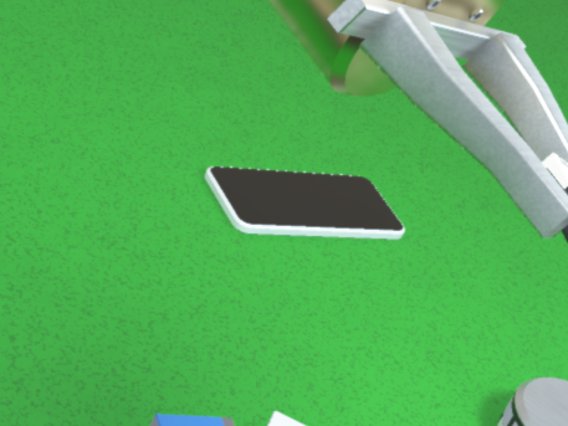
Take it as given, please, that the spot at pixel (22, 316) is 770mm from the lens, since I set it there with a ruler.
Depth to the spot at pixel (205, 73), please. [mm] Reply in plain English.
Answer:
It's 1068mm away.
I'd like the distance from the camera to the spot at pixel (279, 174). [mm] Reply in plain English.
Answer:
The depth is 974mm.
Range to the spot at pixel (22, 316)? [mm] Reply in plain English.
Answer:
The stated value is 770mm.
